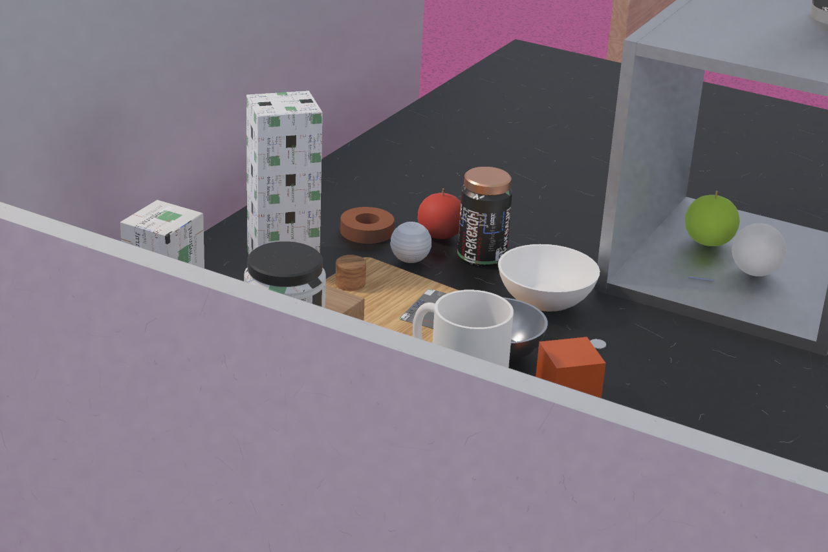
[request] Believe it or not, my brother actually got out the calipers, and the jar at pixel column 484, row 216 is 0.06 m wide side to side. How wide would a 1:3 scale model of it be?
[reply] Going by the figure you gave, it's 0.02 m.
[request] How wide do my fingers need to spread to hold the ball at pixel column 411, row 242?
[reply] 0.05 m
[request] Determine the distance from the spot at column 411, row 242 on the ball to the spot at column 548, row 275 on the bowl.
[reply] 0.17 m
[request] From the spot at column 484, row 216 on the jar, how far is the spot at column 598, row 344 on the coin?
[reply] Straight line: 0.23 m.
